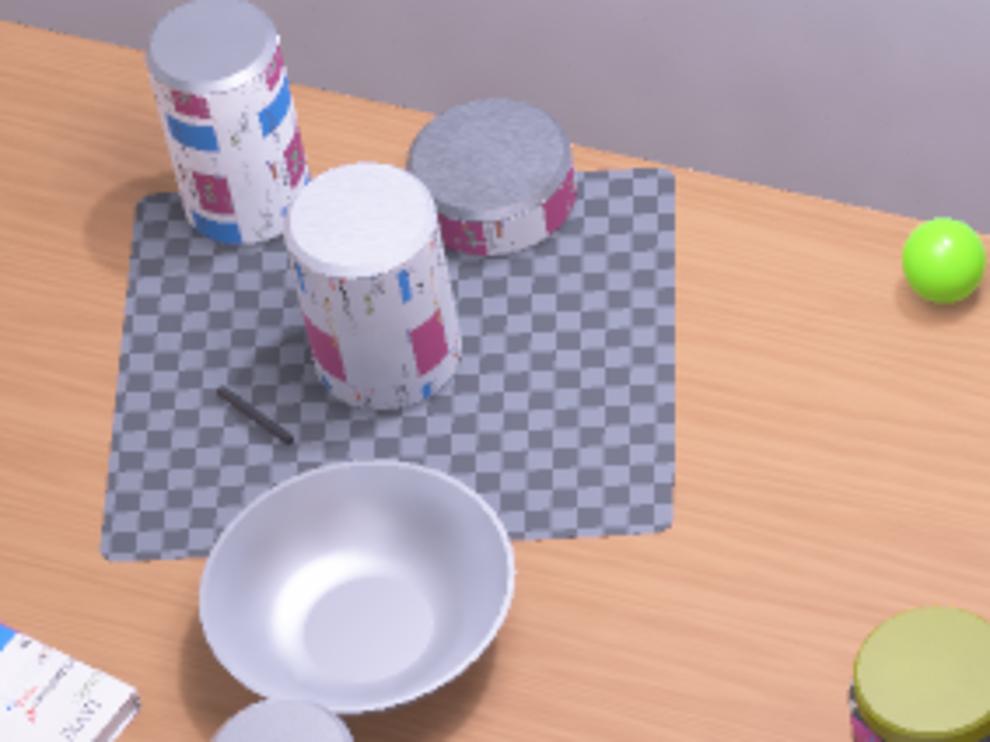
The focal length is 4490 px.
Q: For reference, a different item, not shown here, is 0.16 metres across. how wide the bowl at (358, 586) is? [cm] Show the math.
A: Depth ~ 214.0 cm
Opposite edges: (201, 588), (512, 588)
Apparent span = 512 - 201 = 311 px
Real span = depth * apparent span / focal length = 214.0 * 311 / 4490 = 14.8 cm
